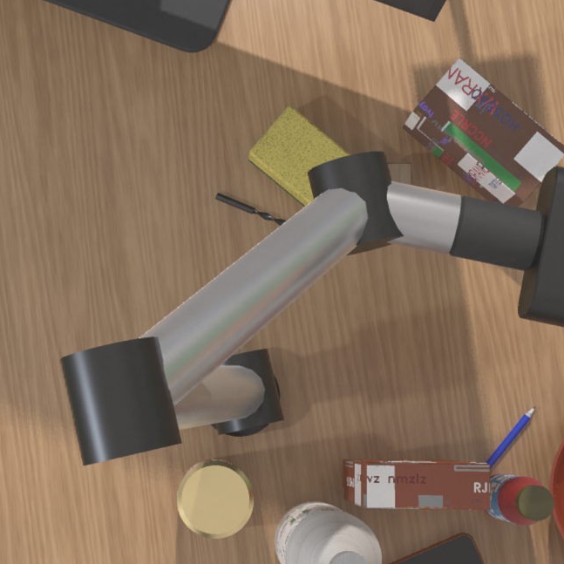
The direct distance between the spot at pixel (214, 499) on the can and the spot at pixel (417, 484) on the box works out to 6.8 inches.
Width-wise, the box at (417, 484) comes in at 1.5 inches.
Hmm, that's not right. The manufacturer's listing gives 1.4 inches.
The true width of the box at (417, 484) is 1.4 inches.
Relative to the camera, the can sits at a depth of 41.4 inches.
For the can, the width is 2.3 inches.
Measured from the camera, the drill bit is 46.7 inches away.
